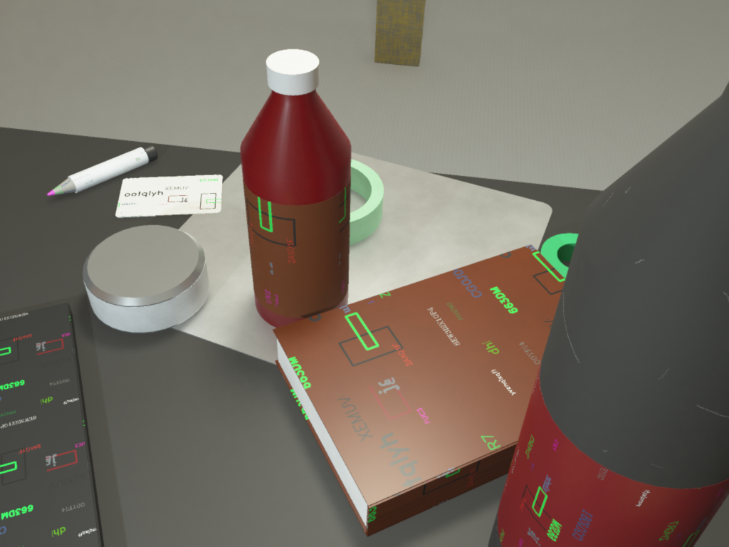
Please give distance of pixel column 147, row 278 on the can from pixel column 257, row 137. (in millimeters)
~141 mm
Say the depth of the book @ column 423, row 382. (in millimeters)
Depth: 462 mm.
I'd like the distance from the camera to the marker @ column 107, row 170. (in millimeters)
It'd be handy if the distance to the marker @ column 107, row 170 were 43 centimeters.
649 mm.
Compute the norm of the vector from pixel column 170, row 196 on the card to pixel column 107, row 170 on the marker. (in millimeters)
61 mm or so.
